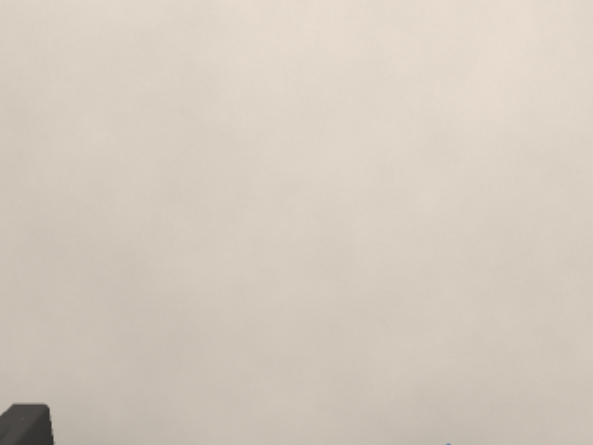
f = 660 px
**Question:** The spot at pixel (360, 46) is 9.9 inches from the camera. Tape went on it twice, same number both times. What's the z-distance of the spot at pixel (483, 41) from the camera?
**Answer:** Relative to the camera, the spot at pixel (483, 41) sits at a depth of 9.7 inches.

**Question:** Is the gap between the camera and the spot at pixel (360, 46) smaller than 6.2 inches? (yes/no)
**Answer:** No.

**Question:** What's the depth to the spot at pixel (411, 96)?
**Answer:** The distance from the camera to the spot at pixel (411, 96) is 9.9 inches.

